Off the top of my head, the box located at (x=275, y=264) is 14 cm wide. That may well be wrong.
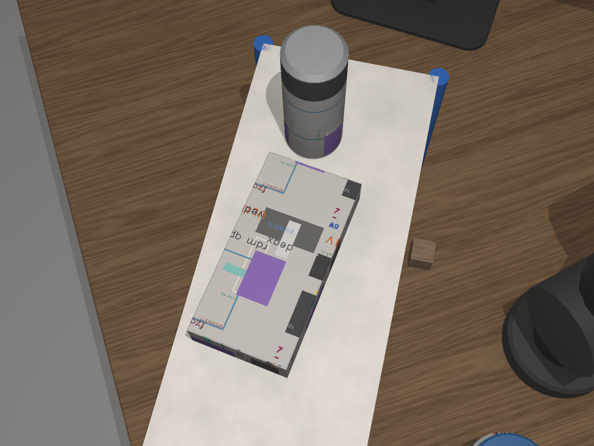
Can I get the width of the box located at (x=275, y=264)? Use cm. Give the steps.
Distance from the camera ≈ 63.0 cm
Opposite edges: (227, 242), (325, 281)
Apparent span = √((325 − 227)² + (281 − 242)²) = 105 px
Focal length ≈ 770 px
True span = distance from the camera × apparent span / focal length = 63.0 × 105 / 770 = 8.6 cm
